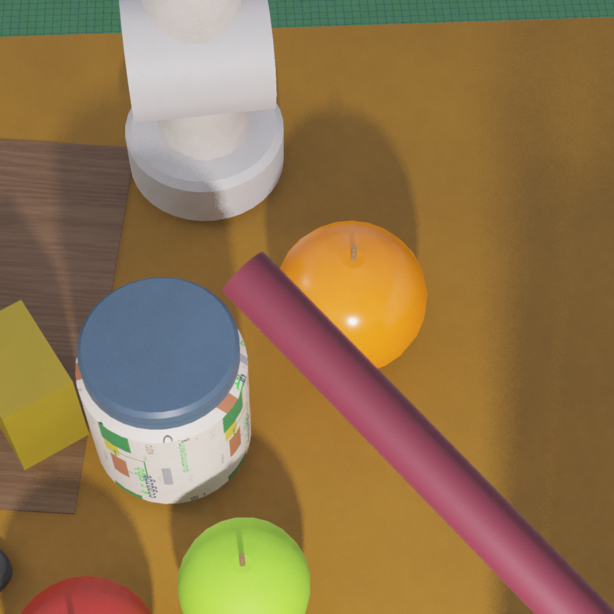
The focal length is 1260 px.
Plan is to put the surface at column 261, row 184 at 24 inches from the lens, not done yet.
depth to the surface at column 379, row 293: 23.7 inches
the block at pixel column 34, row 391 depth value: 22.9 inches
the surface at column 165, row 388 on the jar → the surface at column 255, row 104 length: 6.7 inches
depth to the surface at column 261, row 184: 27.2 inches
